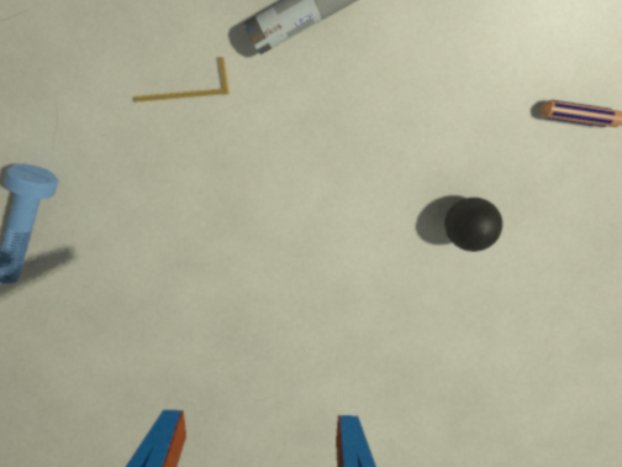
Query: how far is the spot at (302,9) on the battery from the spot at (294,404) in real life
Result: 32.5 centimetres
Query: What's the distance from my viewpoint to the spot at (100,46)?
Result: 28.3 centimetres
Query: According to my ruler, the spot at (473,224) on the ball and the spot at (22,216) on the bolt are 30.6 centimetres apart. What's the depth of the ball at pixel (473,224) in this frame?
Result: 29.6 centimetres
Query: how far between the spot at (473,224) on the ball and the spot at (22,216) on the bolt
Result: 30.6 centimetres
